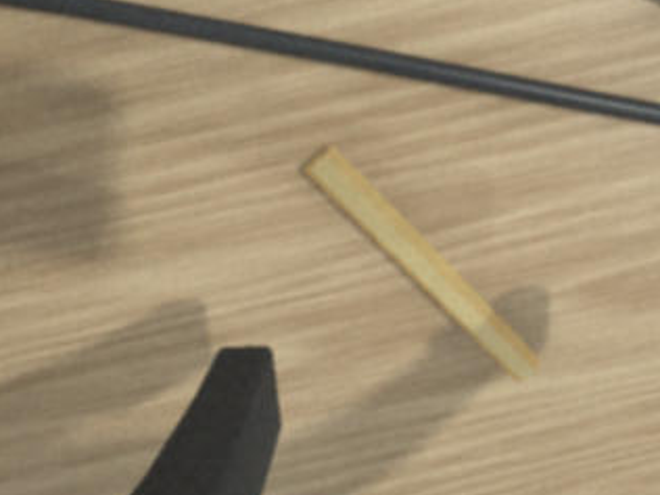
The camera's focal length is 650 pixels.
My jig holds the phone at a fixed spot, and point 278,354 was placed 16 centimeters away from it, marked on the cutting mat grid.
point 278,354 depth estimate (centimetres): 16
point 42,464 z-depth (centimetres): 17.7
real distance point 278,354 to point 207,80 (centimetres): 6.5
